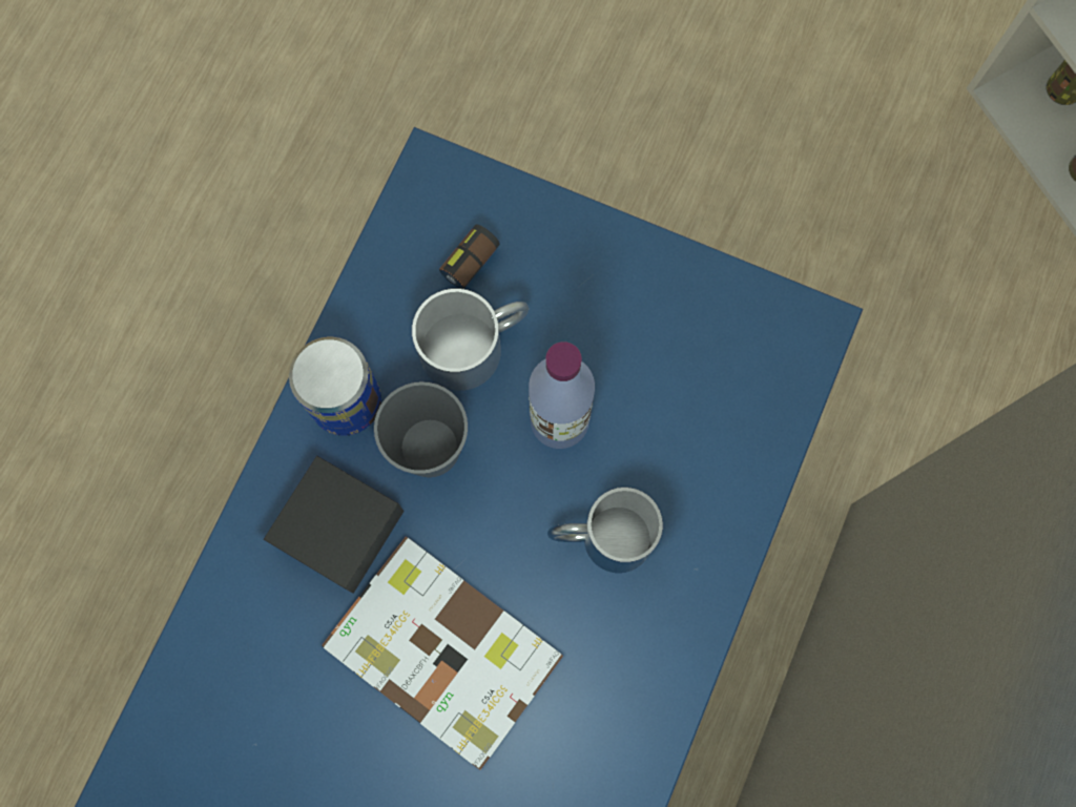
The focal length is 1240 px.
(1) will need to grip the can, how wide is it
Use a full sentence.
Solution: The span of the can from edge to edge is 71 mm.
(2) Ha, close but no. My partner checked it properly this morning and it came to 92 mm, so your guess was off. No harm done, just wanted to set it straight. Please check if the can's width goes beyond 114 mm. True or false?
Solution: false
